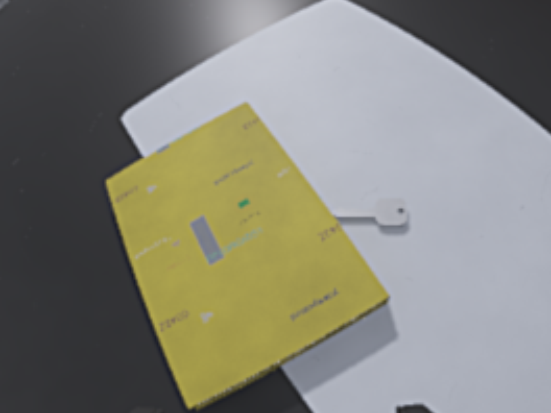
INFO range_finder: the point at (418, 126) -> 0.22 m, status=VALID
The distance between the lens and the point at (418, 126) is 0.22 m.
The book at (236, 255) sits 0.19 m from the camera.
